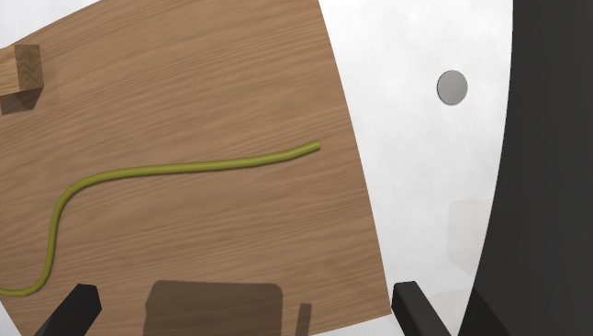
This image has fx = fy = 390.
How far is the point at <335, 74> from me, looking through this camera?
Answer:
around 248 mm
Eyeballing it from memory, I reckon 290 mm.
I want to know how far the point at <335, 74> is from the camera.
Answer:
around 248 mm
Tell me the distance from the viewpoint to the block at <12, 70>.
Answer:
around 203 mm
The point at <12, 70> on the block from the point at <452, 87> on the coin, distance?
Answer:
around 299 mm
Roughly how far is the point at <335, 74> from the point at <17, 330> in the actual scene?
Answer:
around 385 mm
